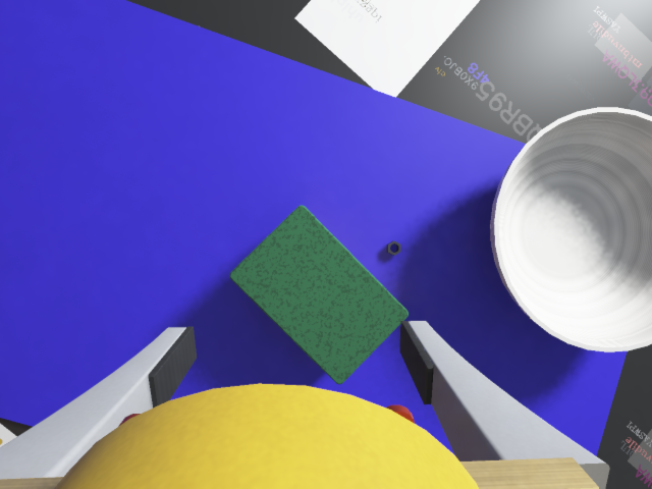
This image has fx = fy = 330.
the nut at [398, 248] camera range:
24.5cm
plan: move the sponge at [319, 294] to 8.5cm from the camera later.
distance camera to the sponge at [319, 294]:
20.8cm
